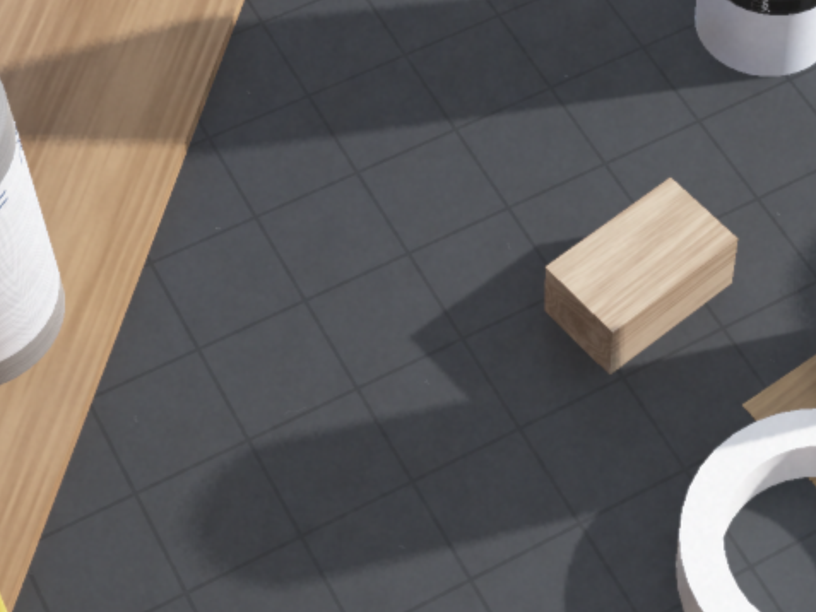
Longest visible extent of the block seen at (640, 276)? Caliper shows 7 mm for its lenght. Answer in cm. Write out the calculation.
7 mm can't be right, so I'll go by the picture.
Distance ≈ 84.8 cm
Edge pixels: (564, 330), (714, 217)
Span in pixels = √((714 − 564)² + (330 − 217)²) = 188 px
Focal length ≈ 2220 px
Actual span = distance × span in pixels ÷ focal length = 84.8 × 188 ÷ 2220 = 7.2 cm
